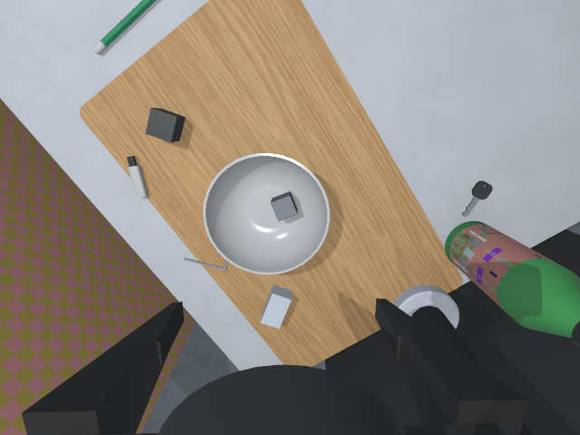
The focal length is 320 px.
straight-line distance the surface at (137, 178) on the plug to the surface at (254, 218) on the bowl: 15.4 cm
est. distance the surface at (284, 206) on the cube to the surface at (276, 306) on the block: 14.3 cm
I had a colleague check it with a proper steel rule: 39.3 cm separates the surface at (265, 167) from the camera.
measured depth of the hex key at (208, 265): 44.5 cm
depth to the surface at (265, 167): 39.3 cm
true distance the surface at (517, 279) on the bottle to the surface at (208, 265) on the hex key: 35.4 cm
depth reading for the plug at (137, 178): 40.4 cm
